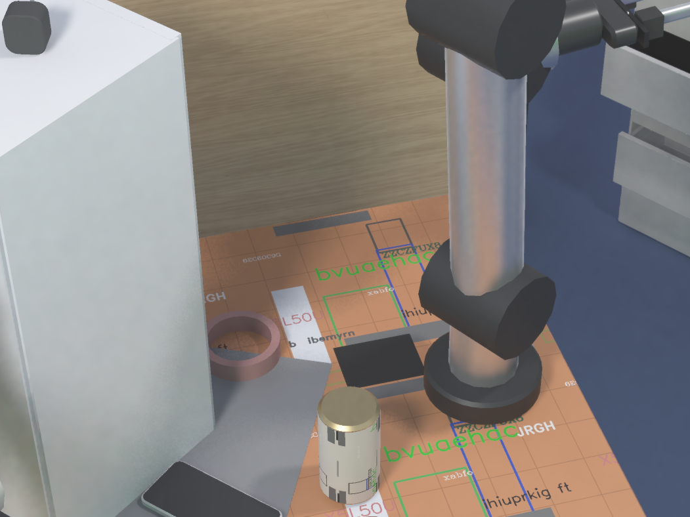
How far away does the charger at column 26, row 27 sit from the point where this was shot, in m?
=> 1.55 m
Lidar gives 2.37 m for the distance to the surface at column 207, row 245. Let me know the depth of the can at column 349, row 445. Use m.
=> 1.94 m
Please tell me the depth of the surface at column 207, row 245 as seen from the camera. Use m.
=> 2.37 m
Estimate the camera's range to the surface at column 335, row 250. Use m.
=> 2.36 m
